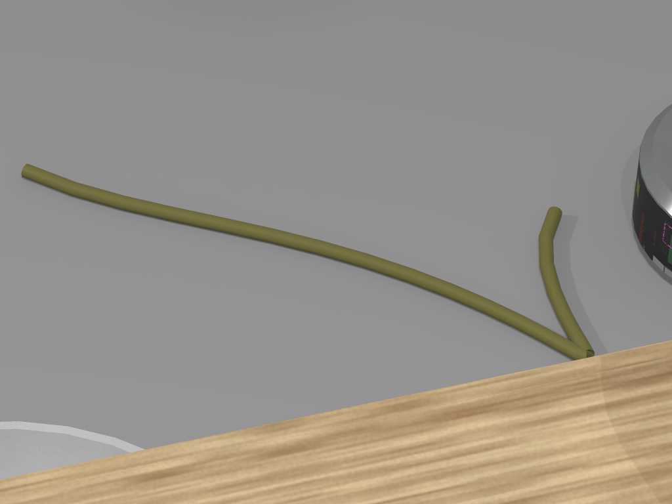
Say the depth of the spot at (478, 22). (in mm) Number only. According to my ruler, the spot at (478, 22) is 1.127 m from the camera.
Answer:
1127
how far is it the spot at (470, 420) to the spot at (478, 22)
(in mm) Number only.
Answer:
611
